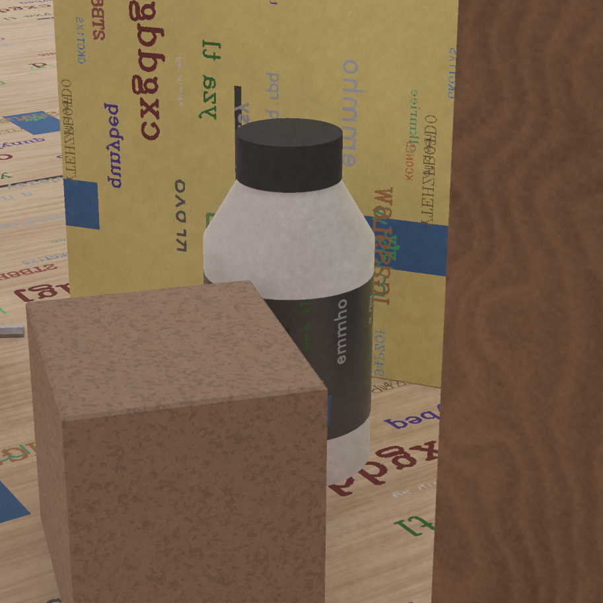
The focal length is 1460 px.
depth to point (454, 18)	17.3 inches.
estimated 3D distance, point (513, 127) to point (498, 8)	0.8 inches.
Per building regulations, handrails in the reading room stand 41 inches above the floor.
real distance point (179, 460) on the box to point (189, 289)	2.8 inches.
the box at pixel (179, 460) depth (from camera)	13 inches.
